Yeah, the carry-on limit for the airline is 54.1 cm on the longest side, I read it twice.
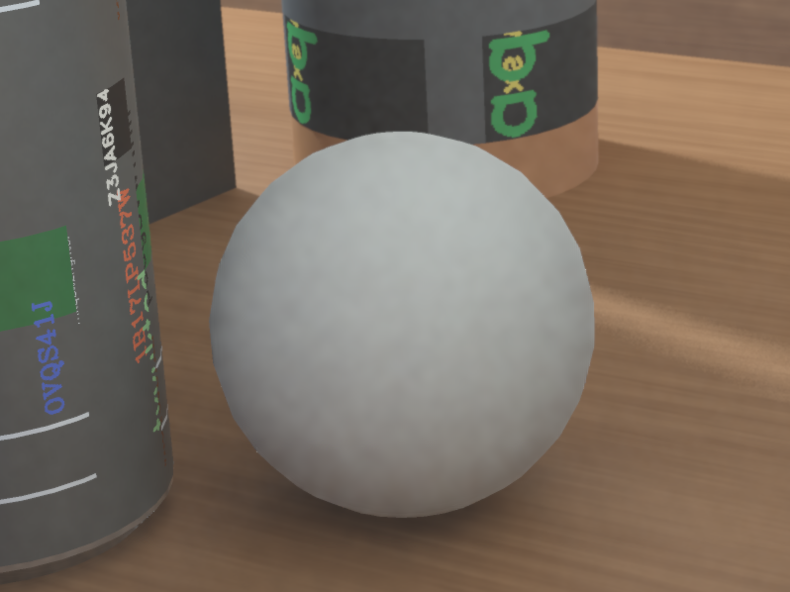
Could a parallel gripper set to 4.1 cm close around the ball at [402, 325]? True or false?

False.

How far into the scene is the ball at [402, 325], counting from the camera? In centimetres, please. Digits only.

27

